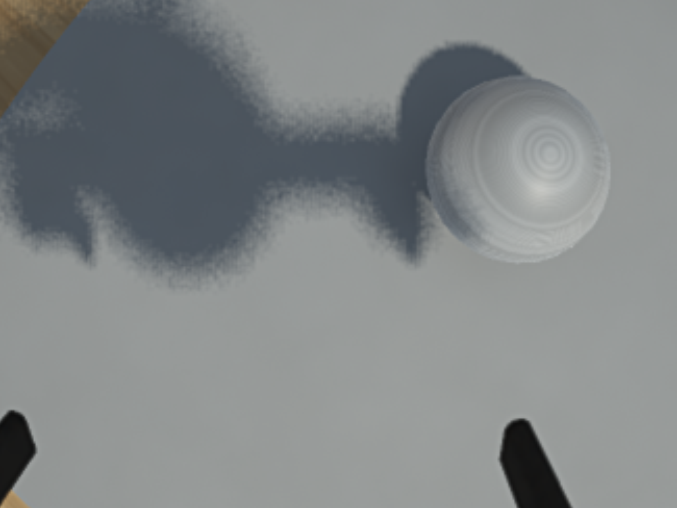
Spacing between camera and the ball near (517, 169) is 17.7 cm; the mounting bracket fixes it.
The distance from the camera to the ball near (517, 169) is 17.7 cm.
